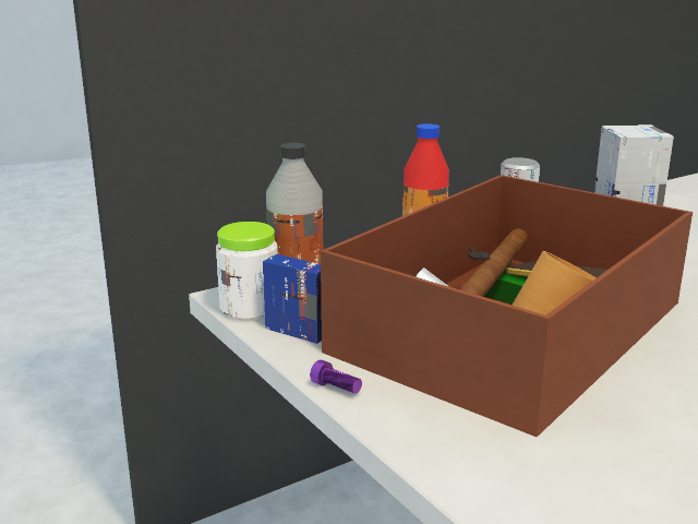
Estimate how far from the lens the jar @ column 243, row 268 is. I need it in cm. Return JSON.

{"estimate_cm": 94.6}

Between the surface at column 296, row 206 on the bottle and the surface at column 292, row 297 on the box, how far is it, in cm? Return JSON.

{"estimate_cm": 12.4}

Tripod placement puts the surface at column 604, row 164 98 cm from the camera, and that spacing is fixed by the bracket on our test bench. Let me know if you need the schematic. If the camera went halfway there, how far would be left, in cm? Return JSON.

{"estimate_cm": 49}

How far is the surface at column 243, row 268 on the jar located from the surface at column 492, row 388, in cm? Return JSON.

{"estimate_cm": 30.5}

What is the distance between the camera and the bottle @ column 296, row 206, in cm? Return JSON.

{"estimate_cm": 90.1}

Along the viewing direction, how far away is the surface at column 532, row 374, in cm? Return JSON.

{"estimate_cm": 67.1}

